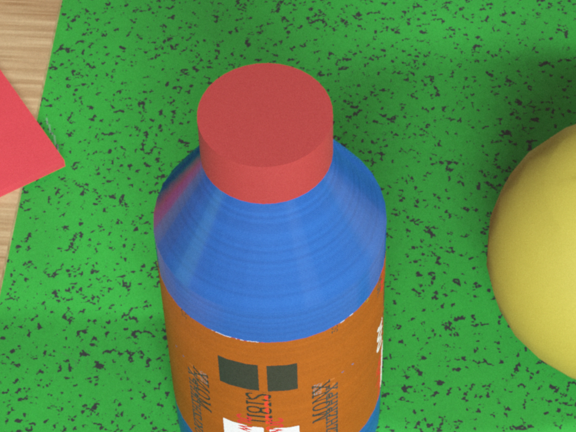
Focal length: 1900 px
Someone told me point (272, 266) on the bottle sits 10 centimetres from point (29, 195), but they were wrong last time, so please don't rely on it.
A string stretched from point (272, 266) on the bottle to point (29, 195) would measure 15.4 centimetres.
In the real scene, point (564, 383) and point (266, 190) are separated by 14 centimetres, point to point.
